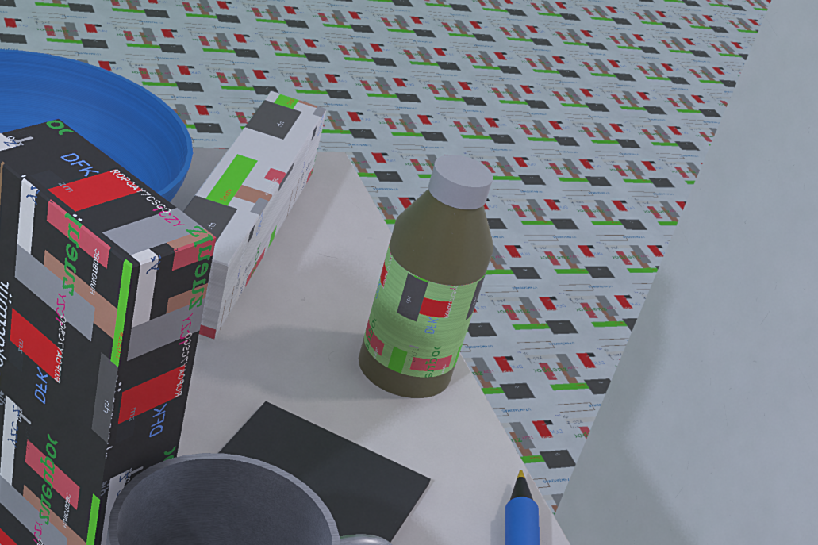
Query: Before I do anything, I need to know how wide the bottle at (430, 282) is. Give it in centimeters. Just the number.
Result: 5.1
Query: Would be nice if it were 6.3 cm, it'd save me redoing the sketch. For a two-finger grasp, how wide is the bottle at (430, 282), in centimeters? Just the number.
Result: 5.1
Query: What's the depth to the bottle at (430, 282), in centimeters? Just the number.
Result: 67.4
